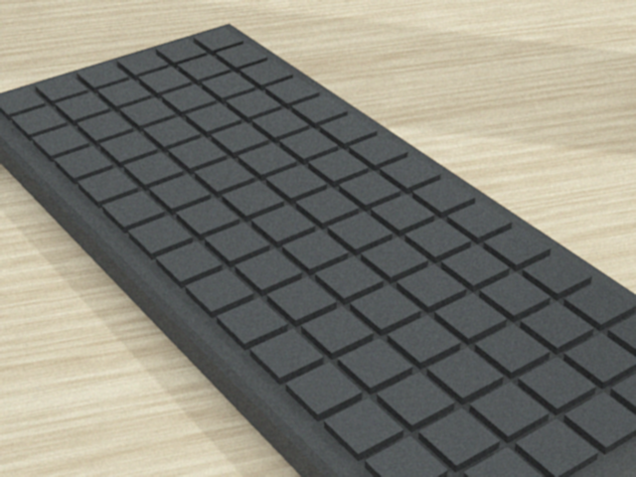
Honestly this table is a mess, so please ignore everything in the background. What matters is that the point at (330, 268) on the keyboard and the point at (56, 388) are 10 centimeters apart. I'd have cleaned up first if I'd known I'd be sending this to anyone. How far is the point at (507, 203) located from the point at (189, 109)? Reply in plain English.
It comes to 13.7 centimeters.

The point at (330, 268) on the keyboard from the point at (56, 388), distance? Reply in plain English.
No need to estimate: it's 10 centimeters.

